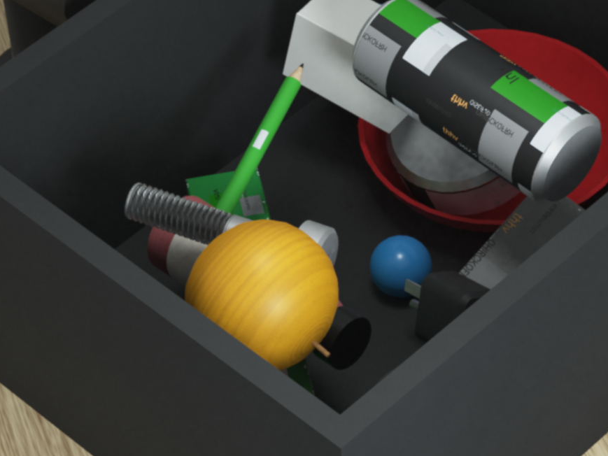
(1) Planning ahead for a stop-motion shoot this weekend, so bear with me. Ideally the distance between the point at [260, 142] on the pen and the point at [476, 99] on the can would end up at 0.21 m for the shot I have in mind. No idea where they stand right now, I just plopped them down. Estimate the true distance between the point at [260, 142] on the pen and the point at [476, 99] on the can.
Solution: 0.12 m
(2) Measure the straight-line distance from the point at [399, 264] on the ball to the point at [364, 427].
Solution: 0.26 m
